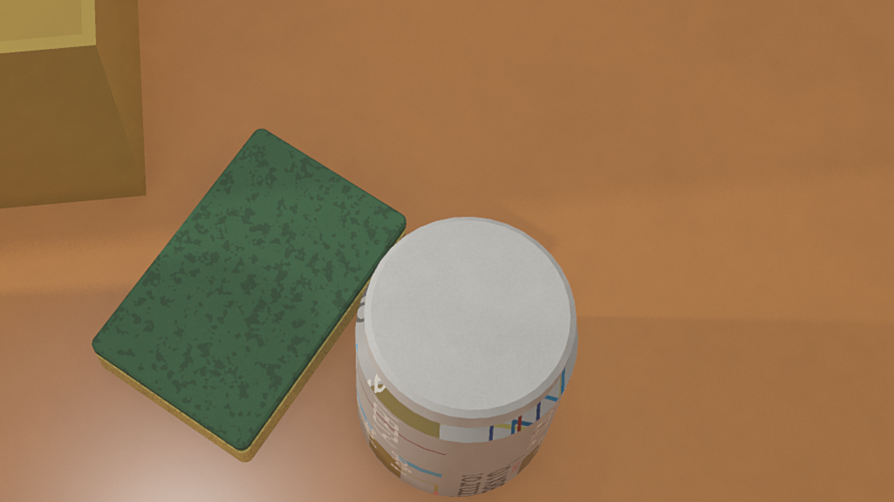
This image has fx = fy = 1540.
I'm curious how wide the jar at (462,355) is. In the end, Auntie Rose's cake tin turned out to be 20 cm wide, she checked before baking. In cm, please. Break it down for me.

Distance ≈ 46.6 cm
Edge pixels: (356, 356), (576, 356)
Apparent size = 576 − 356 = 220 px
Physical size = distance × apparent size / focal length = 46.6 × 220 / 1540 = 6.7 cm
